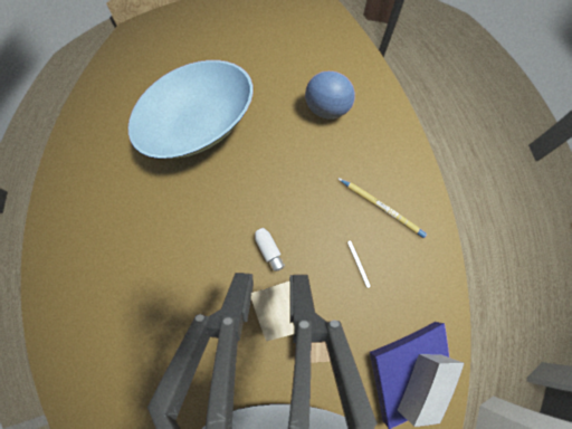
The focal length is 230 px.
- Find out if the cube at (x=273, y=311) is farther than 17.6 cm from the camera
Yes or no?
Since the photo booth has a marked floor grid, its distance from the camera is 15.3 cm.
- No.
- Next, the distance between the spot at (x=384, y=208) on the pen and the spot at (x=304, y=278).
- 13.6 cm.
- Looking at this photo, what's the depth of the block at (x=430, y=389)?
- 11.6 cm.
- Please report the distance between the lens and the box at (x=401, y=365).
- 15.3 cm.
